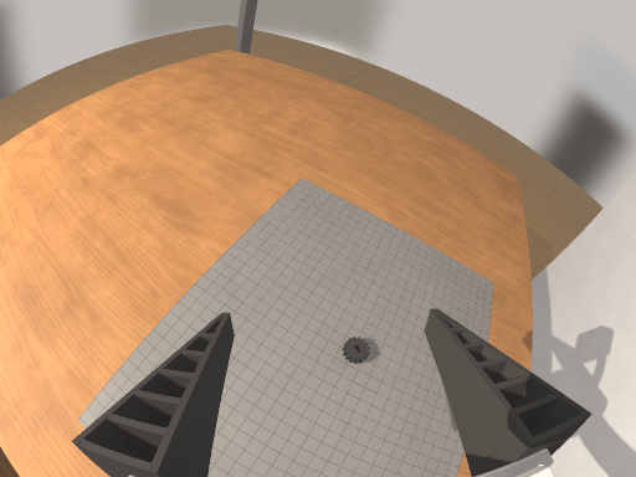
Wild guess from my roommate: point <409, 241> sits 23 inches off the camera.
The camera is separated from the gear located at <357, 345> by 10 inches.
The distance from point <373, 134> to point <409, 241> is 11 inches.
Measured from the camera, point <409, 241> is 14 inches away.
